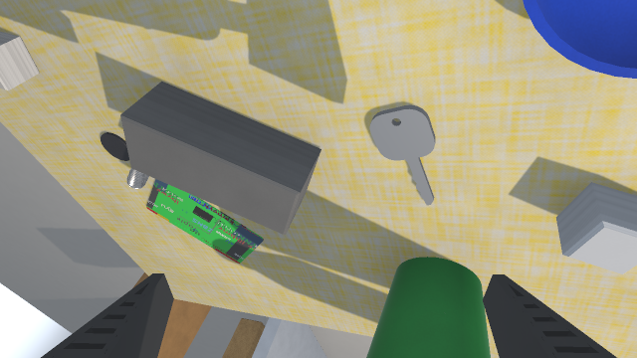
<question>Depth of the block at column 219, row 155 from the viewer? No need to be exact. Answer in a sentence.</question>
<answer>The distance from the camera to the block at column 219, row 155 is 16 cm.</answer>
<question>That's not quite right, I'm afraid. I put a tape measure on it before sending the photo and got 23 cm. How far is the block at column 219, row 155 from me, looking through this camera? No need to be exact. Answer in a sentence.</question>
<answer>Seen from the camera, the block at column 219, row 155 lies at a depth of 23 cm.</answer>
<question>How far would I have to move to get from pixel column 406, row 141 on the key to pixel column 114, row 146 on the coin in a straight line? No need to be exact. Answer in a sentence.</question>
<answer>In the real scene, pixel column 406, row 141 on the key and pixel column 114, row 146 on the coin are separated by 26 cm, point to point.</answer>
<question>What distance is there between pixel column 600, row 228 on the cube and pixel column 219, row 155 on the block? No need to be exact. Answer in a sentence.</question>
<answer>The Euclidean distance from pixel column 600, row 228 on the cube to pixel column 219, row 155 on the block measures 22 cm.</answer>
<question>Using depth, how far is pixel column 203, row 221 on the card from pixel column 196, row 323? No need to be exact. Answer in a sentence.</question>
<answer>Taking depth into account, pixel column 203, row 221 on the card and pixel column 196, row 323 are 209 cm apart.</answer>
